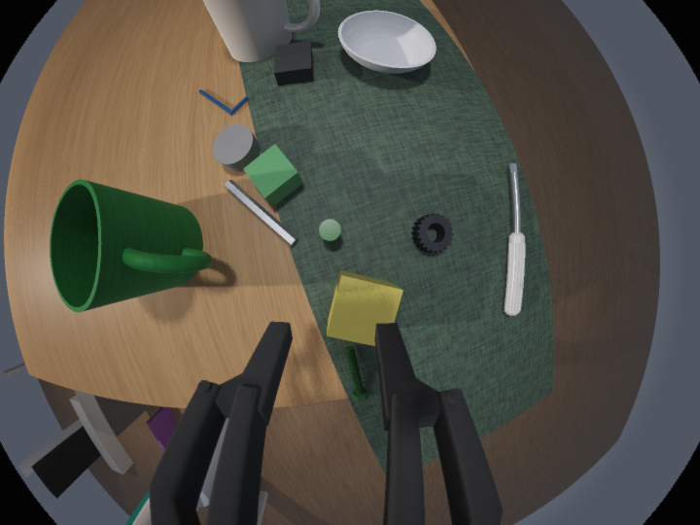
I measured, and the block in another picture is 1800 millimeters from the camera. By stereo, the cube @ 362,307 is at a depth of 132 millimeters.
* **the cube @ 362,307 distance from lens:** 132 millimeters
